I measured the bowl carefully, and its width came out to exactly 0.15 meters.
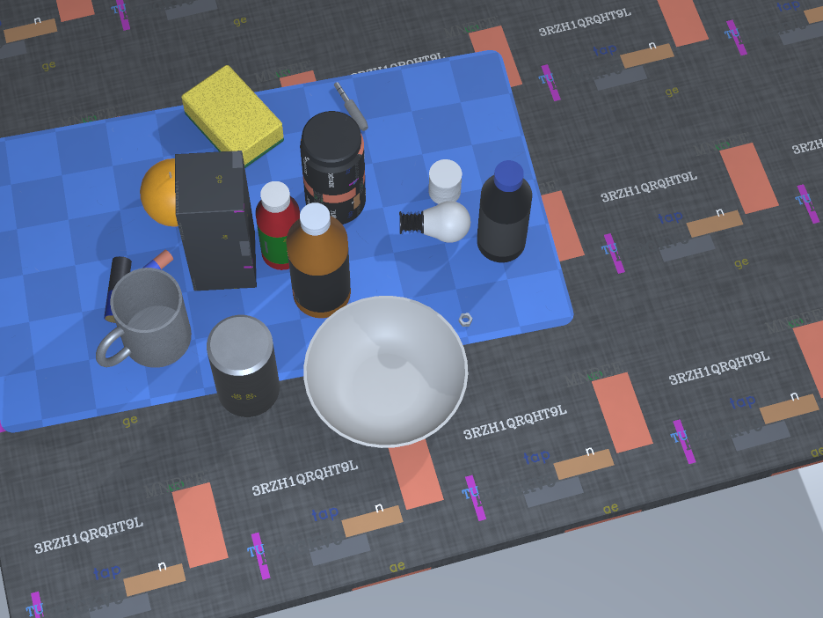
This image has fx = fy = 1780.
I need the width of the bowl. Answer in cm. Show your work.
Actual size ≈ 15.0 cm (given)
There's nothing to calculate: the width is 15.0 cm.
